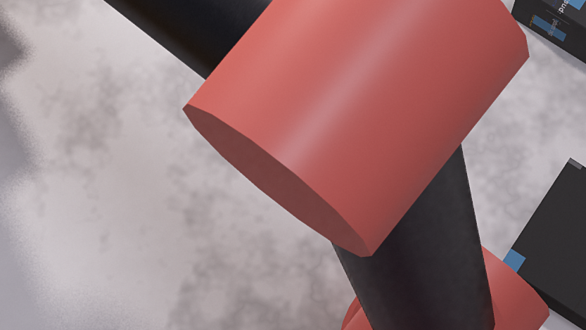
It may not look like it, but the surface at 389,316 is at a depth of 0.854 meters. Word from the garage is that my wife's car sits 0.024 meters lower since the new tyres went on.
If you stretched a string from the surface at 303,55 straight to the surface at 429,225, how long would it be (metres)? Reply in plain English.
Between the surface at 303,55 and the surface at 429,225, the distance is 0.136 meters.

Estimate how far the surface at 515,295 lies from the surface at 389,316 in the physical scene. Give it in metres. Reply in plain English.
The straight-line distance between the surface at 389,316 and the surface at 515,295 is 0.15 meters.

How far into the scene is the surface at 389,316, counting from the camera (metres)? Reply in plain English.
Seen from the camera, the surface at 389,316 lies at a depth of 0.854 meters.

